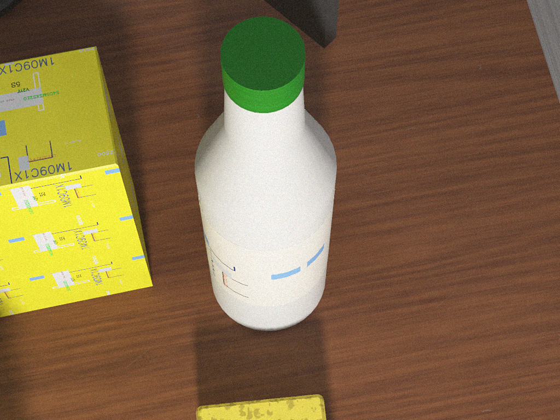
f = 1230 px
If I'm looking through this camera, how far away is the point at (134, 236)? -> 577 mm.
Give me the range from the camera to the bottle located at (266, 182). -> 485 mm.
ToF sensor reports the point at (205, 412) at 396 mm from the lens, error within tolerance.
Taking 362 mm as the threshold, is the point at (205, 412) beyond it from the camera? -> Yes.
